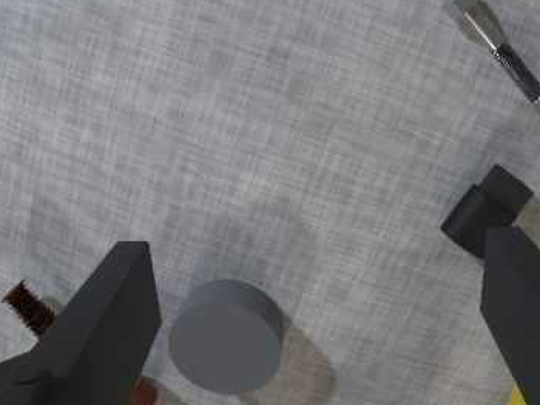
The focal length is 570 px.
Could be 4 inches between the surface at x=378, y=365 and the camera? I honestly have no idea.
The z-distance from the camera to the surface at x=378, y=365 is 10 inches.
